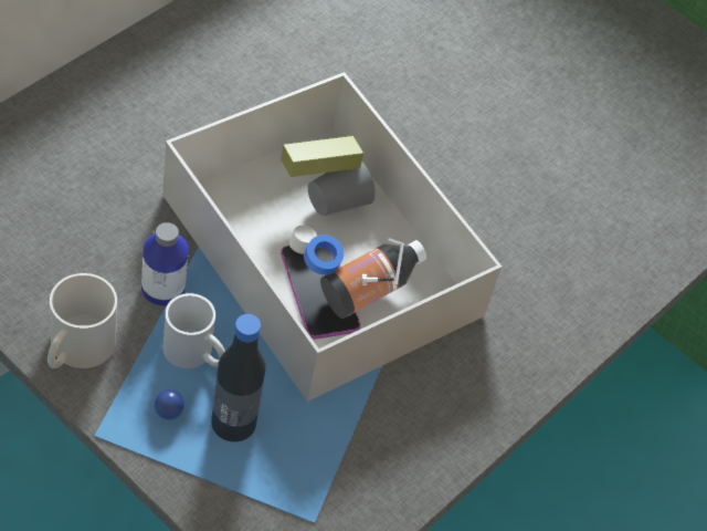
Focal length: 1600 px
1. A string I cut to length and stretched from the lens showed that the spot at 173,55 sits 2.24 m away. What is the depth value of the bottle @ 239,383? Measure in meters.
1.78
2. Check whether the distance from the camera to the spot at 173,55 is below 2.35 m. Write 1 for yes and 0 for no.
1
